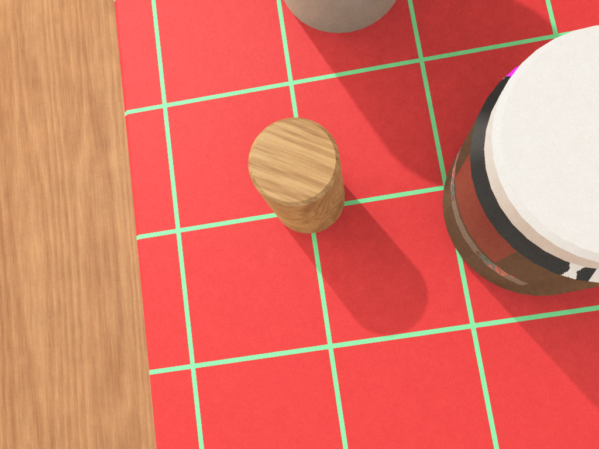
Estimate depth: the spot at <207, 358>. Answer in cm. Approximately 26 cm
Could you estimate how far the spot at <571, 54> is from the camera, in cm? Approximately 17 cm
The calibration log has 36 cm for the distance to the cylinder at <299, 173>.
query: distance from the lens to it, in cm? 36 cm
